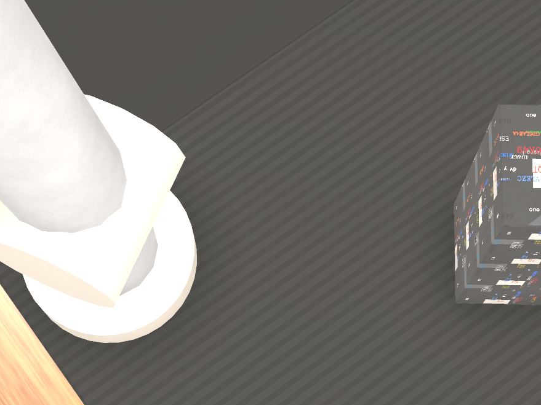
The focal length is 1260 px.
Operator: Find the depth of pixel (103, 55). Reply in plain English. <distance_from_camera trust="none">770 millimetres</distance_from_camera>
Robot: Pixel (103, 55) sits about 929 millimetres away.
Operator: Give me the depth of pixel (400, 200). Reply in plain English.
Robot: It's about 901 millimetres away.
